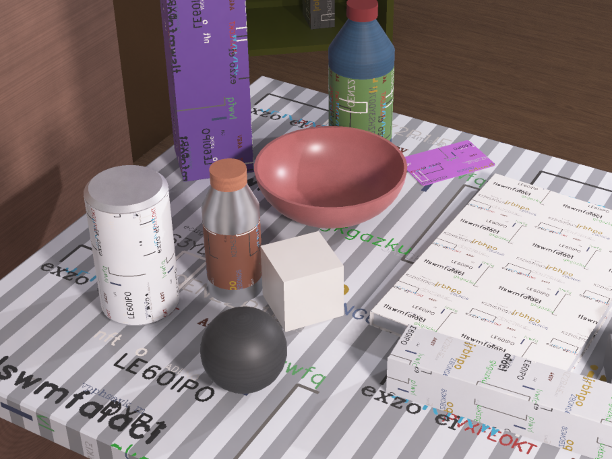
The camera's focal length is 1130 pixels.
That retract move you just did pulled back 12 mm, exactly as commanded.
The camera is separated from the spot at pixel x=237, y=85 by 1074 mm.
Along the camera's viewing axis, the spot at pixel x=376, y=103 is 1109 mm out.
